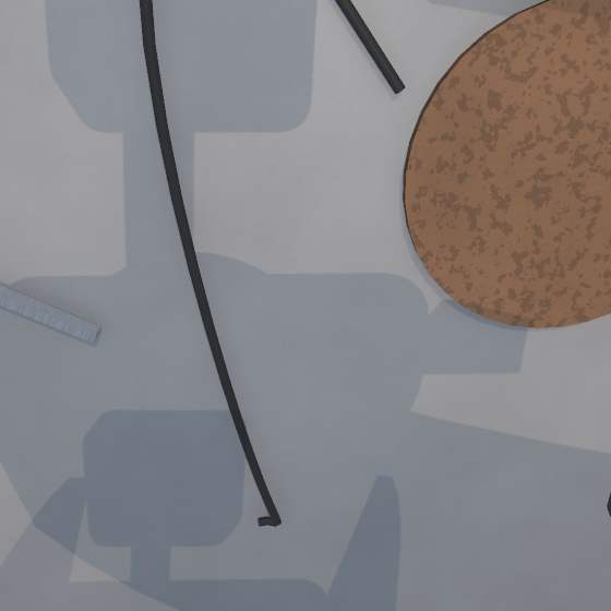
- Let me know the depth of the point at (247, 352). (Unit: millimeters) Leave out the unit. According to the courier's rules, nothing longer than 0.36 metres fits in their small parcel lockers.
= 209
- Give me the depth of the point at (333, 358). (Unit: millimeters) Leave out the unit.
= 212
